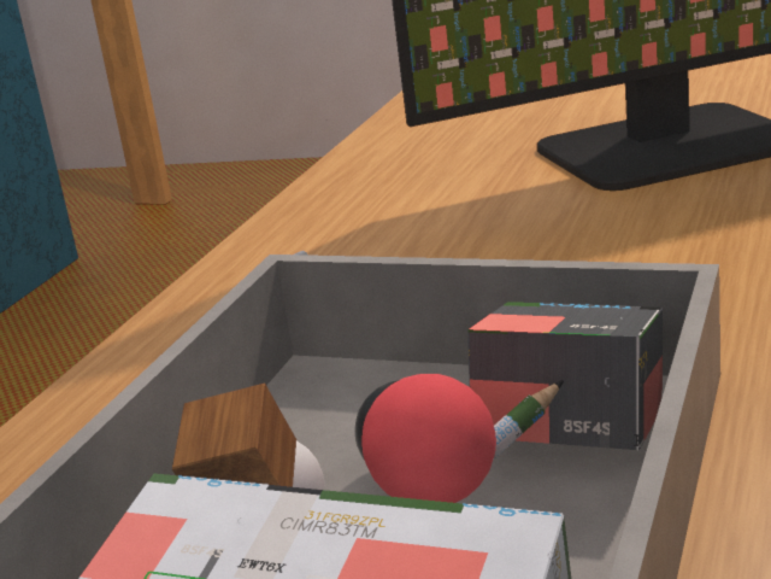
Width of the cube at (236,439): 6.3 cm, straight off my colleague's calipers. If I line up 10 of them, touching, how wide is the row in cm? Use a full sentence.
That would be 63 cm.
